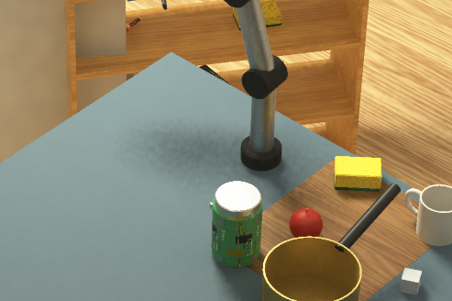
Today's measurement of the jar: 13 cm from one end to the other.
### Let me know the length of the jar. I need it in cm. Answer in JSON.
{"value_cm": 13}

